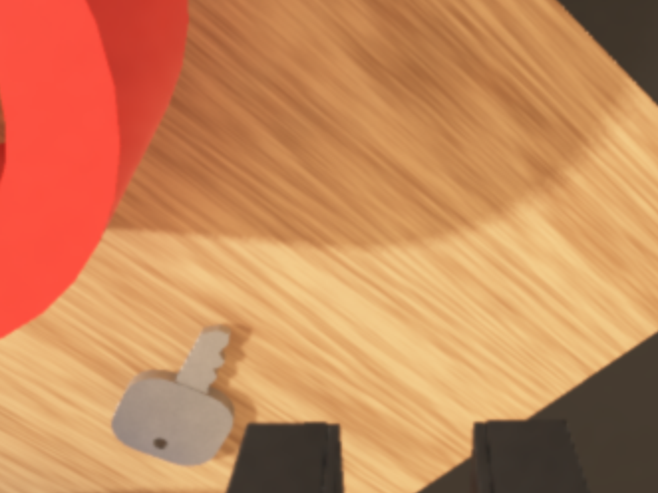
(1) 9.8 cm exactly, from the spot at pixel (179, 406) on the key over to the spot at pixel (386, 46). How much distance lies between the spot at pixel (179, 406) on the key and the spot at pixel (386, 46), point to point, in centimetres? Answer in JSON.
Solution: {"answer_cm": 9.8}
